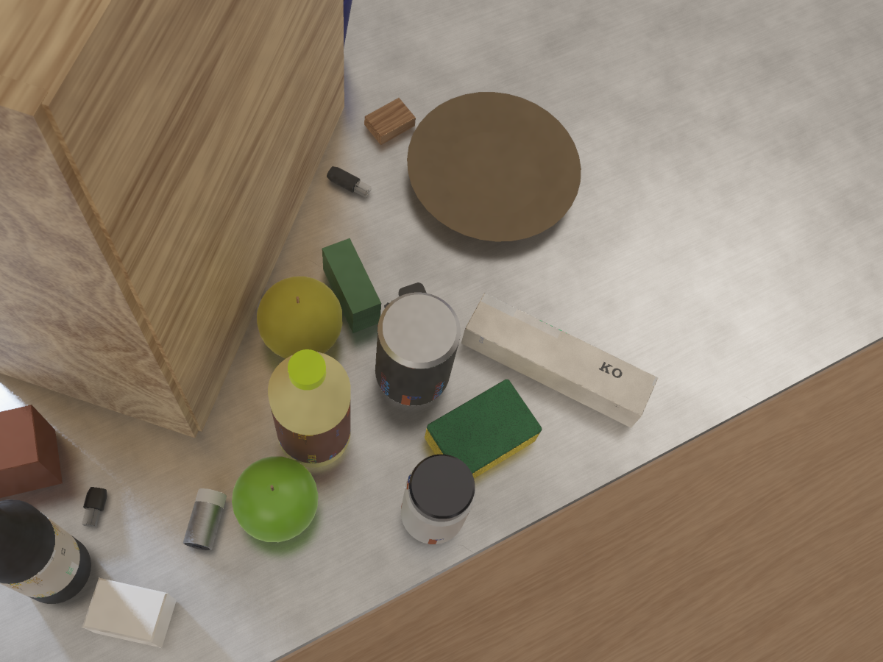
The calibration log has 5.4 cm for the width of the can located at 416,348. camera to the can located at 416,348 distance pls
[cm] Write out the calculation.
Actual size ~ 5.4 cm (as stated)
Edge pixels: (377, 339), (454, 358)
Size in pixels = sqrt((454 - 377)**2 + (358 - 339)**2) = 79 px
Focal length ~ 970 px
Distance = focal length * actual size / size in pixels = 970 * 5.4 / 79 = 66.3 cm
